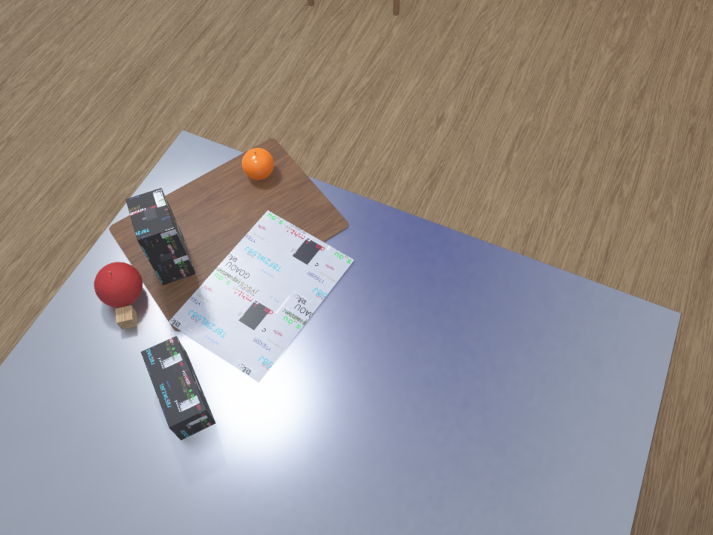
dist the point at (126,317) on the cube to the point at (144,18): 209 cm
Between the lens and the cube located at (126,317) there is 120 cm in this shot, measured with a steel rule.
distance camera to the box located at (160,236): 113 cm
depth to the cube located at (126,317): 120 cm
